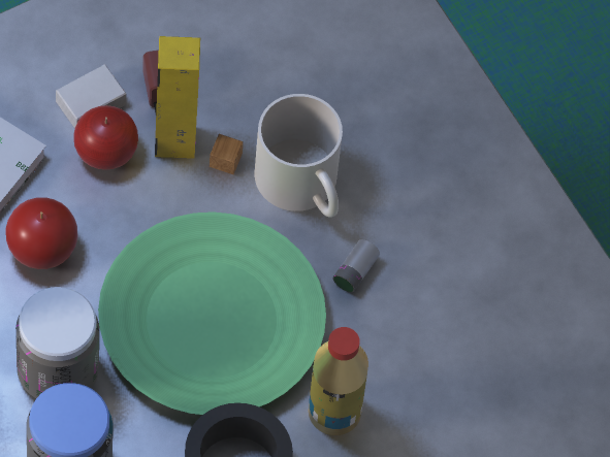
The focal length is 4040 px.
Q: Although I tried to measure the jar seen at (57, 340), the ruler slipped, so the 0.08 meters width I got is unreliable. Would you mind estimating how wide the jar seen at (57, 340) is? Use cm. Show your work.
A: Depth ~ 396.4 cm
Edge pixels: (17, 343), (98, 340)
Apparent span = sqrt((98 - 17)**2 + (343 - 340)**2) = 81 px
Physical span = depth * apparent span / focal length = 396.4 * 81 / 4040 = 7.9 cm
